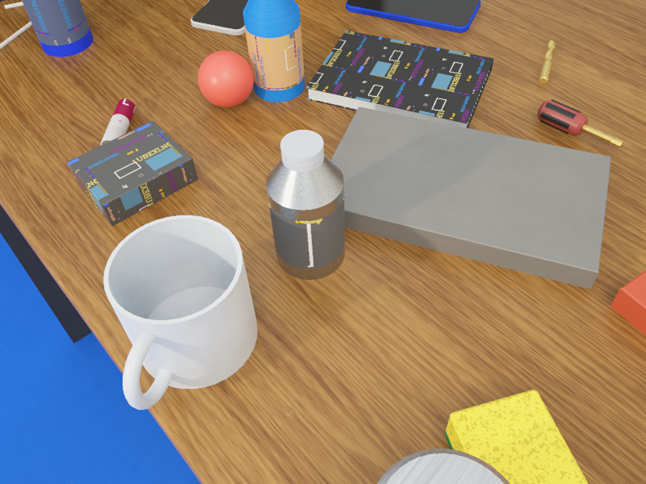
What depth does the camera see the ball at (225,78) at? 60.9 centimetres
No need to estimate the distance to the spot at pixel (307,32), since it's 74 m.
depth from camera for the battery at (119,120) 61.7 centimetres
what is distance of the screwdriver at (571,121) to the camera 58.9 centimetres
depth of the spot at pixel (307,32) 74 m can't be right. It looks like about 74.1 centimetres.
